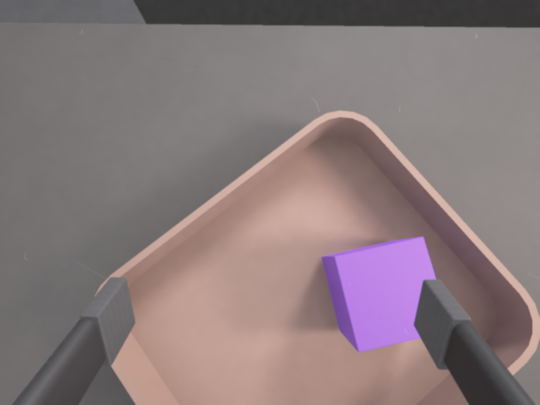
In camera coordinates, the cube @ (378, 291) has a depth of 0.168 meters.
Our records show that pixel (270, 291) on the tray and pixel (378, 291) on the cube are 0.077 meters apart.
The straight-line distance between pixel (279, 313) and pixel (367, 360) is 0.065 meters.
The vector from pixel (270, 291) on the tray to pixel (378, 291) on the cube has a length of 0.077 meters.
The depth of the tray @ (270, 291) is 0.217 meters.
